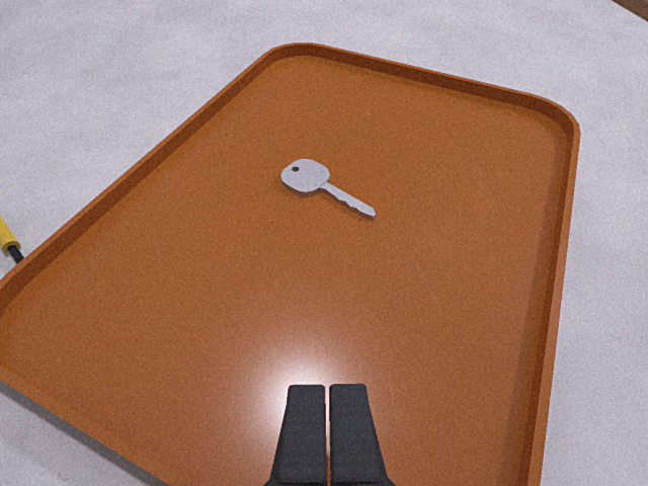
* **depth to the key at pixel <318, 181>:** 19.4cm.
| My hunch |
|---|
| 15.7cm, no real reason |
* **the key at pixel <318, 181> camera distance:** 19.4cm.
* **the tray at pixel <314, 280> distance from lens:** 16.3cm.
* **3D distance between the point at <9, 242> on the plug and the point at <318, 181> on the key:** 13.7cm.
